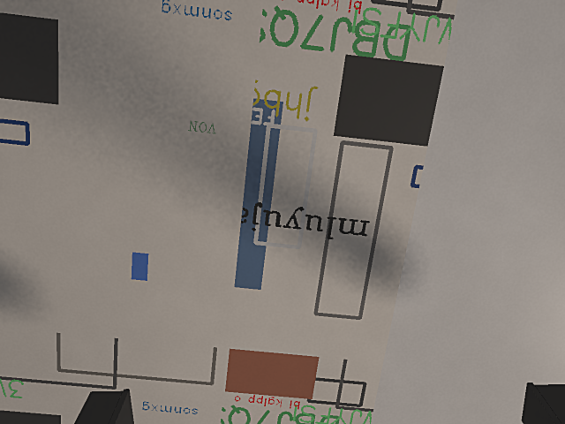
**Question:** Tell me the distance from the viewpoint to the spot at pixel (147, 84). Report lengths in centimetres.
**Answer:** 14.7 cm

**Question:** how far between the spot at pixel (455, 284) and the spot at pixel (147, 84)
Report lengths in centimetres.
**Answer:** 11 cm

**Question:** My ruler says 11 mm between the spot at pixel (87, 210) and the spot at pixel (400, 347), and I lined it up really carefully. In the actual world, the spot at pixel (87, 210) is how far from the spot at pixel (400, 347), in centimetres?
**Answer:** About 10.7 cm, going by the photo. Is 11 mm a typo?

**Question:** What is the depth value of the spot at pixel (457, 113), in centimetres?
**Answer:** 15.3 cm

